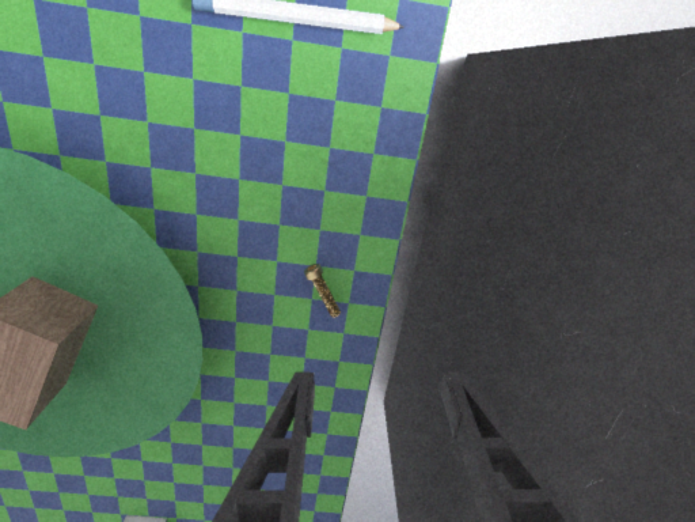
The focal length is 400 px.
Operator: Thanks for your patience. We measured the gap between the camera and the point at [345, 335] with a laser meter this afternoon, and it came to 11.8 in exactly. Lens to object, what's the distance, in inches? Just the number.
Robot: 11.8
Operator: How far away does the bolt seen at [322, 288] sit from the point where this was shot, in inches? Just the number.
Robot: 10.7
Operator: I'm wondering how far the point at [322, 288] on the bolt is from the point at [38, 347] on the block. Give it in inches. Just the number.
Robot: 6.9
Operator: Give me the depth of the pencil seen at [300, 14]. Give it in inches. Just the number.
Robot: 8
